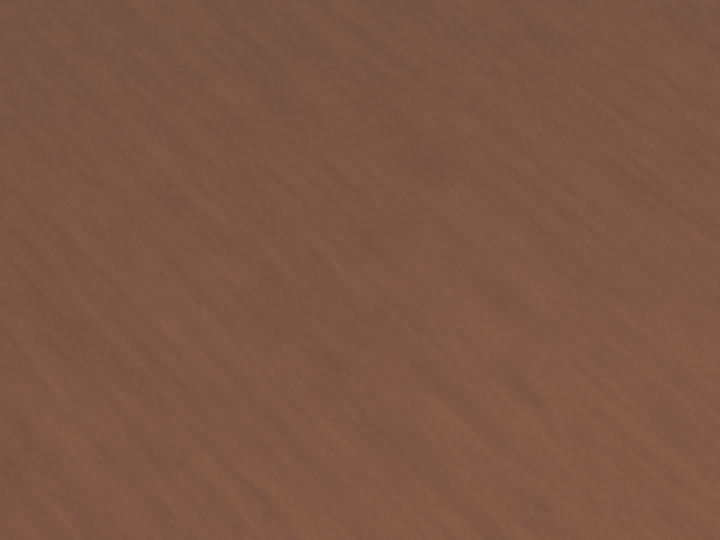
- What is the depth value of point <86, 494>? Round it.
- Close to 247 cm.
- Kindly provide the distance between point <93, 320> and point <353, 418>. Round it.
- About 28 cm.
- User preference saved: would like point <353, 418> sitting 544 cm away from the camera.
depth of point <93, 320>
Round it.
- Looks like 272 cm.
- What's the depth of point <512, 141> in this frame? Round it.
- Roughly 300 cm from the viewpoint.
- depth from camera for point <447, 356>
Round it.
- Looks like 265 cm.
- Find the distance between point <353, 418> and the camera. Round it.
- About 257 cm from the camera.
